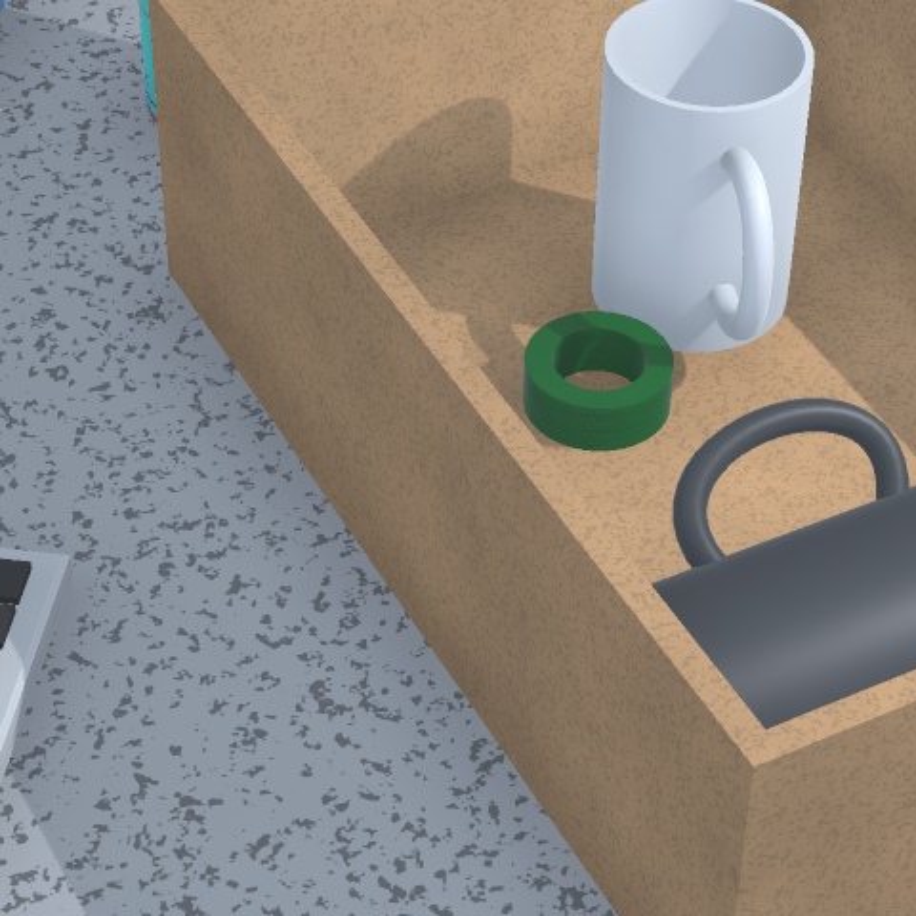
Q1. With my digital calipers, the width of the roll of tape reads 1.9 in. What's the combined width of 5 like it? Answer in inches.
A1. 9.5

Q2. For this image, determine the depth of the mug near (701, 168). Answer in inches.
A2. 36

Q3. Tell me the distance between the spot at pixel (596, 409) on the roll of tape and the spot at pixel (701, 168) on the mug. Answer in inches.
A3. 3.3

